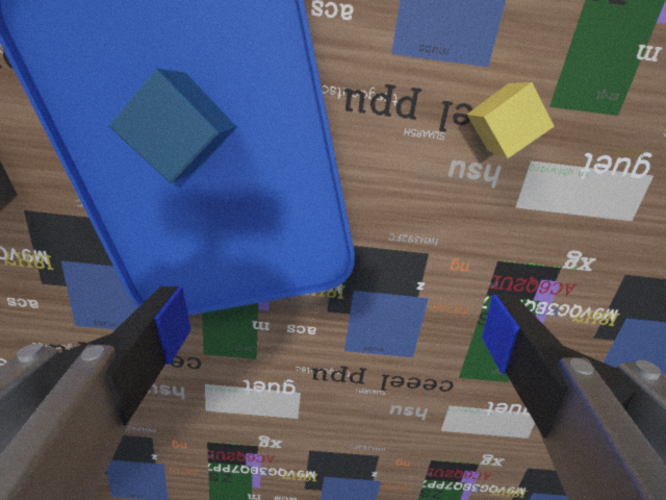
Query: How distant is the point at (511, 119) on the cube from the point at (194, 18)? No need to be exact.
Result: 20 cm
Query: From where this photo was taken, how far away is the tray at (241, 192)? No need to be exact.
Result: 26 cm
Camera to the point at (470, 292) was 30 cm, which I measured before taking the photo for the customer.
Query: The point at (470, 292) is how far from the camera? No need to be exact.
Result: 30 cm
